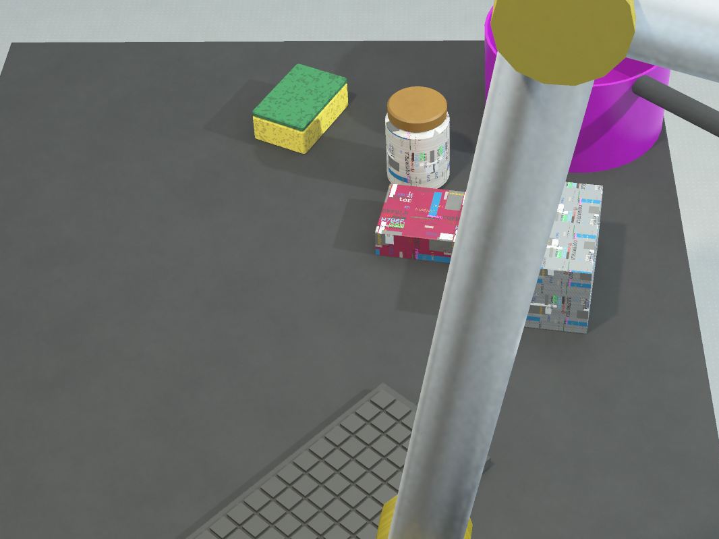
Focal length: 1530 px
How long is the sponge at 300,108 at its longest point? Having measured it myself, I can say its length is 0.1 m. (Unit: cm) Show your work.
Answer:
Real size ≈ 10.0 cm (given)
No estimate is needed, so the answer is 10.0 cm.
